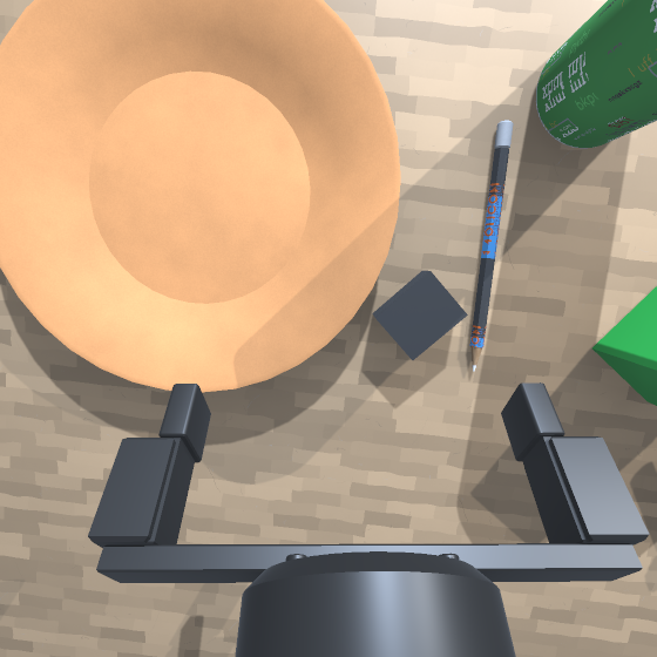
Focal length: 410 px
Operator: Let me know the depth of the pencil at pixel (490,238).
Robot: 214 mm
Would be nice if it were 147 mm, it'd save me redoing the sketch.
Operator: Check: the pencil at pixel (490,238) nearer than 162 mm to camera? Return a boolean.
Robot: false
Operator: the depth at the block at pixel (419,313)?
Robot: 208 mm
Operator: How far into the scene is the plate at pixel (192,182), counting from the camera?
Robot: 216 mm
